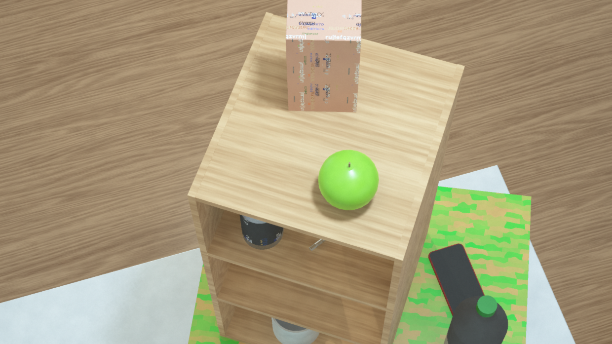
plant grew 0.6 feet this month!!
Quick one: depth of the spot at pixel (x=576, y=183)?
9.9 feet
